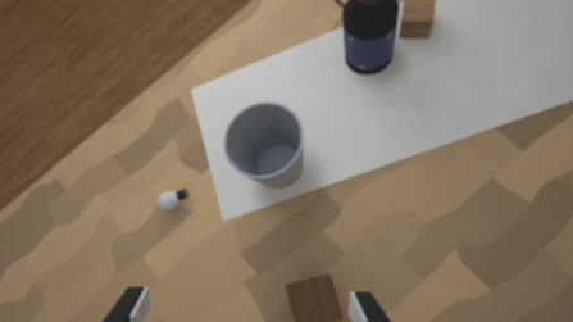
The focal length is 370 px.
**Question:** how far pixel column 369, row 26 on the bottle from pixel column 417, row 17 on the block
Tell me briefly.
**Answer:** Roughly 9.7 cm.

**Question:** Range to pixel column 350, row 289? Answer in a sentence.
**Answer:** It's about 43.4 cm away.

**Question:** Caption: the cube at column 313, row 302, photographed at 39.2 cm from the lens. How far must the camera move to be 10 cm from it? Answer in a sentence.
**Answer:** That comes to 29.2 cm.

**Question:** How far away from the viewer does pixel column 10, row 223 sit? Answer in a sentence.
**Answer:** That's 54.4 cm.

